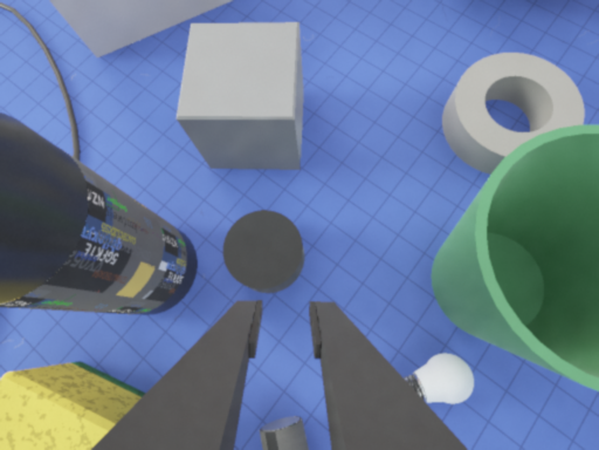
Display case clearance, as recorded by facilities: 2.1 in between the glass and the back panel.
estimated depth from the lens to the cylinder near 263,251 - 6 in
